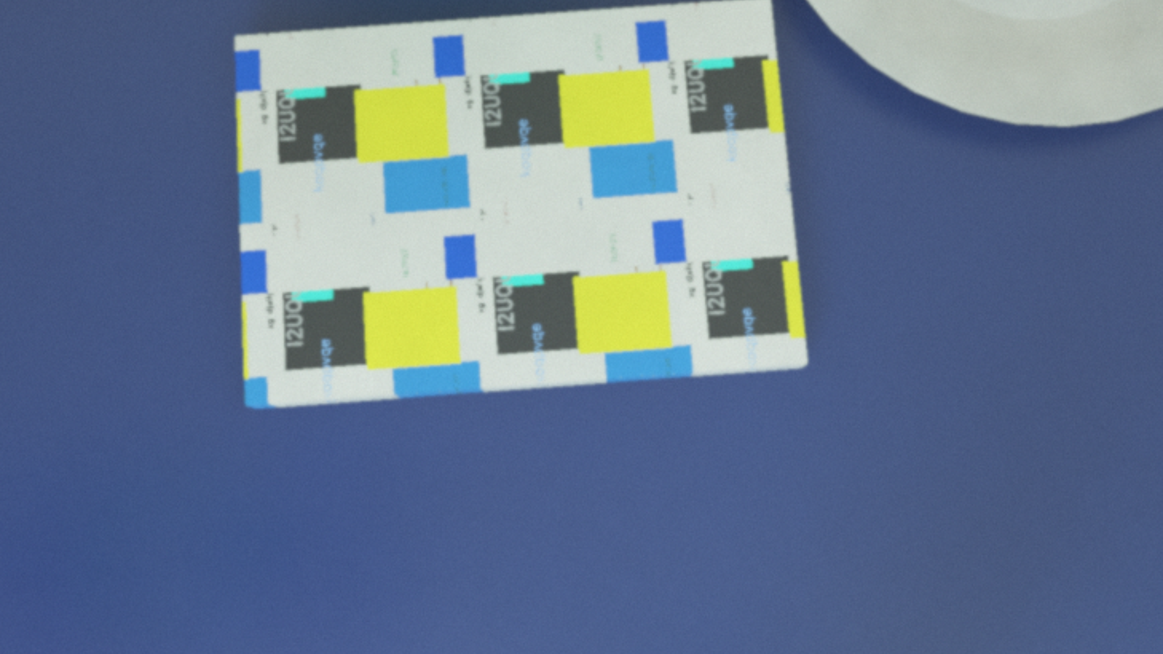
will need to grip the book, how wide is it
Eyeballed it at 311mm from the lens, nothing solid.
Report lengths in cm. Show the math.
Depth ≈ 68.2 cm
Edge pixels: (499, 18), (526, 387)
Size in pixels = sqrt((526 - 499)^2 + (387 - 18)^2) = 370 px
Focal length ≈ 1530 px
True size = depth * size in pixels / focal length = 68.2 * 370 / 1530 = 16.5 cm
